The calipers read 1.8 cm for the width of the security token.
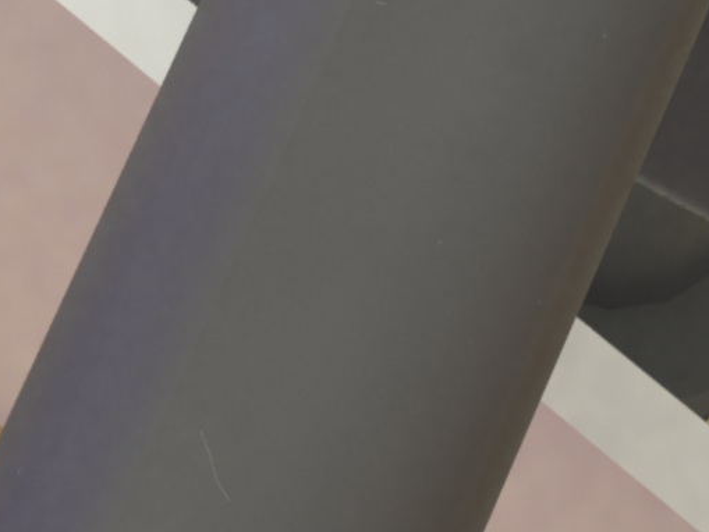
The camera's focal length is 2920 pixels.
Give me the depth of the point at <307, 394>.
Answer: Roughly 43.3 cm
